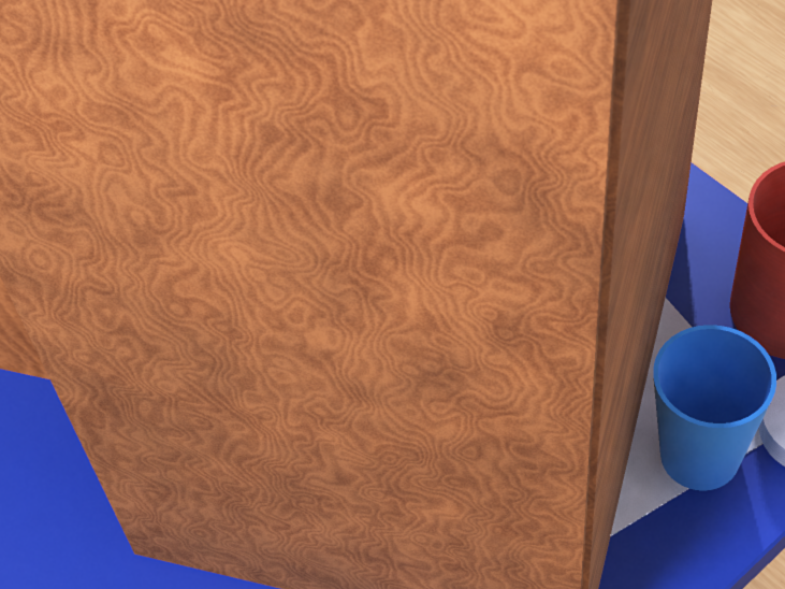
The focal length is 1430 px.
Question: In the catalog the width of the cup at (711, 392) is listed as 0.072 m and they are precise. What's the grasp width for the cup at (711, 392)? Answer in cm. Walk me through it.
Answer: Real size ≈ 7.2 cm (from the question)
So the width is 7.2 cm.
